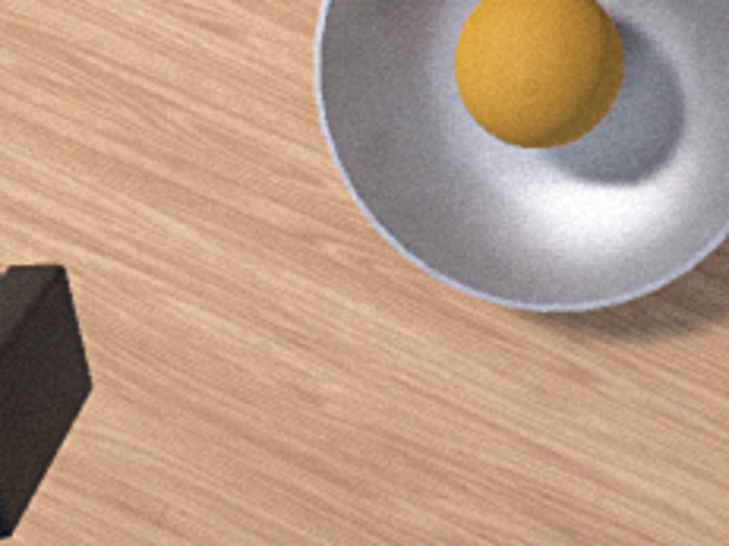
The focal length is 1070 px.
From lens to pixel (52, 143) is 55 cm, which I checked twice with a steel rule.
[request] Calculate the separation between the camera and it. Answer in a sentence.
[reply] The camera is 55 cm from pixel (52, 143).
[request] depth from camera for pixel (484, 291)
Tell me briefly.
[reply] Depth: 45 cm.
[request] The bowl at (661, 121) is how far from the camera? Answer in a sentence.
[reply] That's 43.5 cm.
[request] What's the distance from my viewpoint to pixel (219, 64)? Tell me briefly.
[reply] Depth: 50.3 cm.
